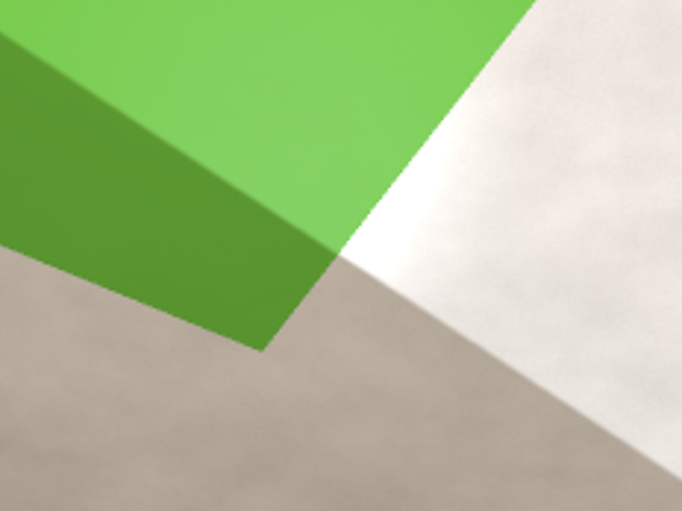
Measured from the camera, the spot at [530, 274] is 13.3 in away.
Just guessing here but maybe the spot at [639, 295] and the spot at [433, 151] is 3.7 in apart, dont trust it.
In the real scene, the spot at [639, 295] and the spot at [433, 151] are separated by 3.5 in, point to point.
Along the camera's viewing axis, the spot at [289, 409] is 15.8 in out.
